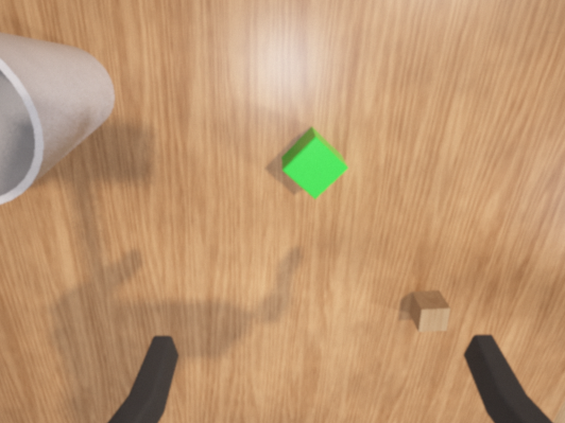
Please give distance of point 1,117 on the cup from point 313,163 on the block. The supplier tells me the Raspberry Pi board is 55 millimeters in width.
168 millimeters
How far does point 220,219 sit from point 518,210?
211 millimeters
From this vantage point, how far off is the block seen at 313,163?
214 millimeters
